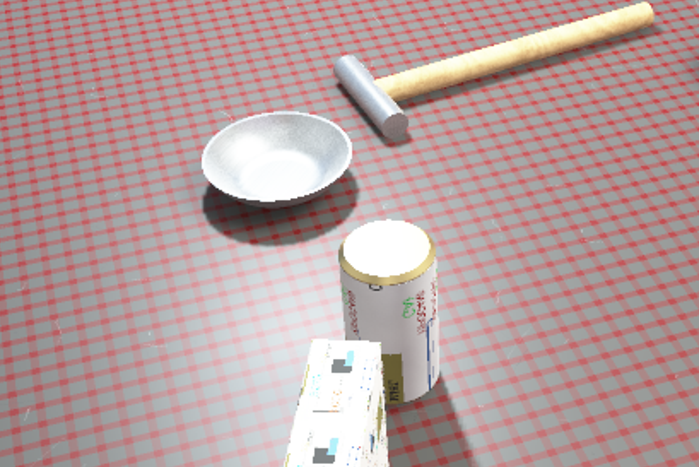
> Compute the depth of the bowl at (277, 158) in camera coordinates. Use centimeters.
117 cm
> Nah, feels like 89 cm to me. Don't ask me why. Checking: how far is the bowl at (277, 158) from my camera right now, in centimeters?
117 cm
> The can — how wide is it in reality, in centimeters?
6 cm
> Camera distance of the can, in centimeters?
88 cm
